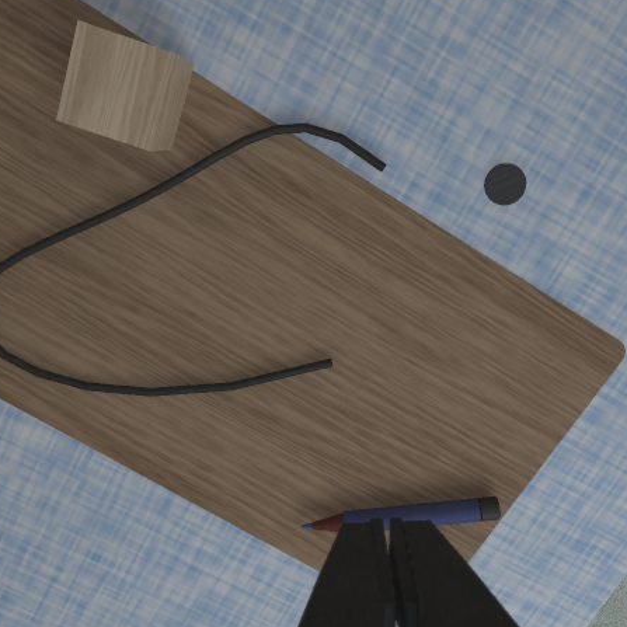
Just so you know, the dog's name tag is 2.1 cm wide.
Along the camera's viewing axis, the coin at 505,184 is 40.6 cm out.
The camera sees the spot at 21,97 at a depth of 40.2 cm.
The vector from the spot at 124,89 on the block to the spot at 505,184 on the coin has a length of 21.2 cm.
